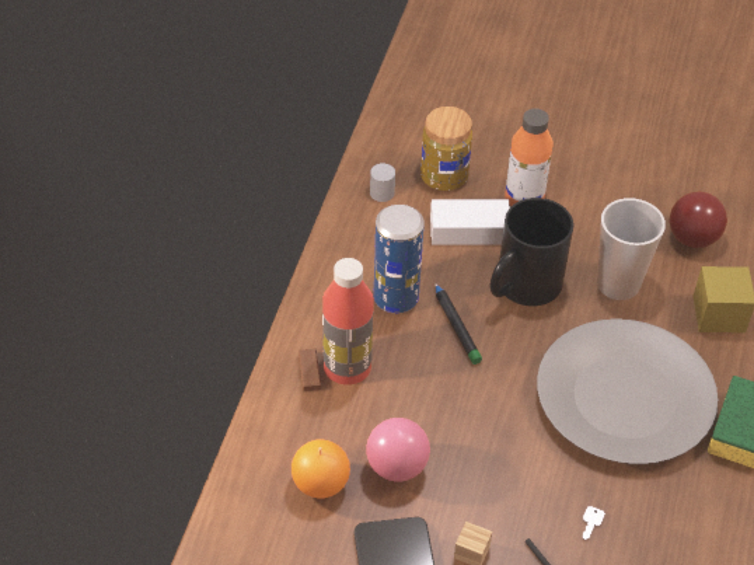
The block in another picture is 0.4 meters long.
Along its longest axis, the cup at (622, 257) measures 0.12 meters.
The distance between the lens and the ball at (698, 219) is 1.7 meters.
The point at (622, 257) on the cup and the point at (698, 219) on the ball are 0.13 meters apart.
